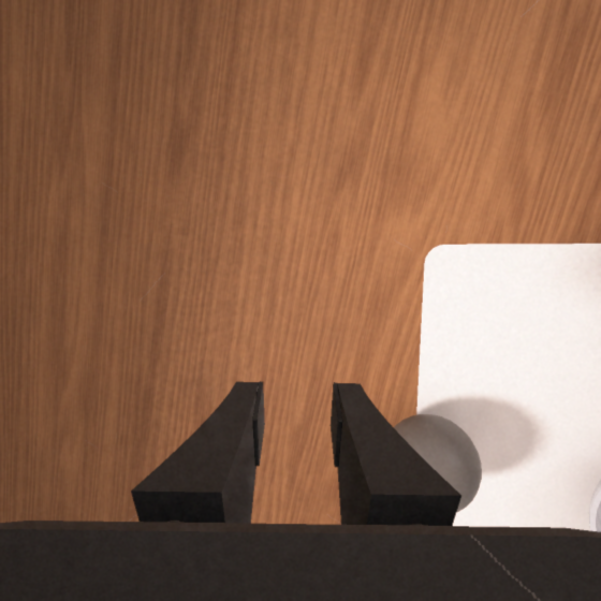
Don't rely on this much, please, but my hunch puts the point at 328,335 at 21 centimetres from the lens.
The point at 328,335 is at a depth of 24.6 centimetres.
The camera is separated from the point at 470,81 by 20.5 centimetres.
